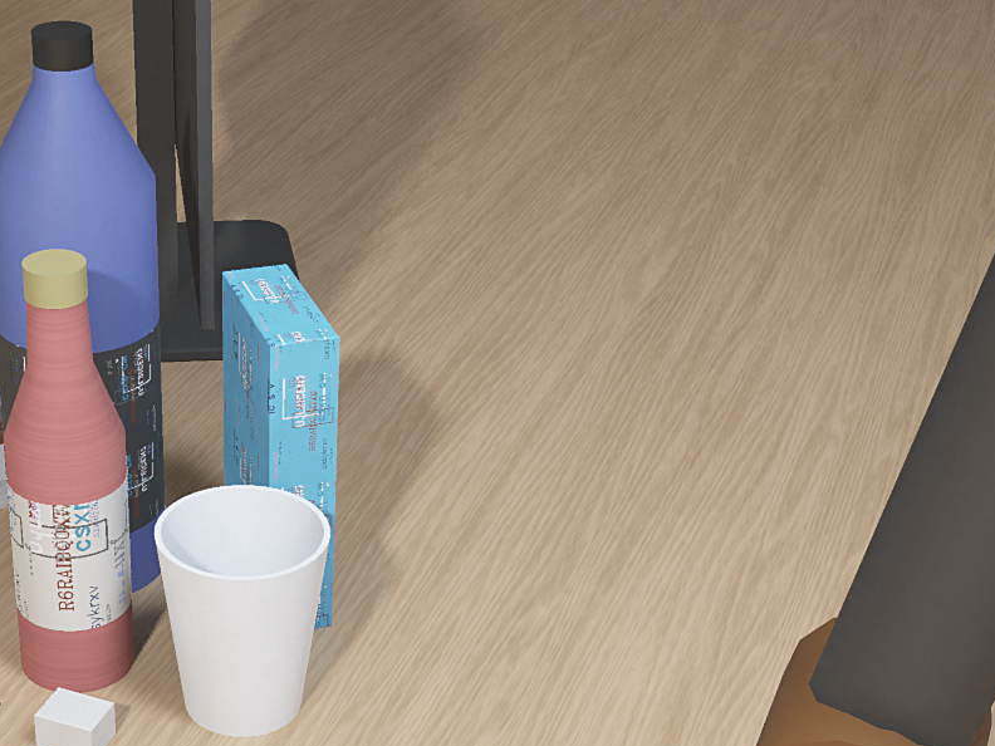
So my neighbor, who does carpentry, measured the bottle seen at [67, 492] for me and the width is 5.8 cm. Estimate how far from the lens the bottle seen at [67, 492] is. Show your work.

Physical size = 5.8 cm (your figure)
Opposite edges: (6, 473), (126, 468)
Size in the image = √((126 − 6)² + (473 − 468)²) = 120 px
Focal length ≈ 1890 px
Distance from the camera = focal length × physical size ÷ size in the image = 1890 × 5.8 ÷ 120 = 91.3 cm
